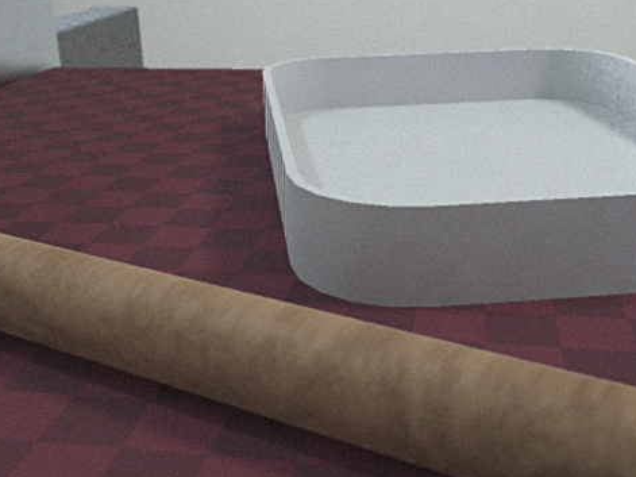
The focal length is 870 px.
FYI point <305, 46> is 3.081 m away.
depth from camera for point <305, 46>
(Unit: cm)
308.1 cm

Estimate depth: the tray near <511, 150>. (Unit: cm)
approx. 34.4 cm

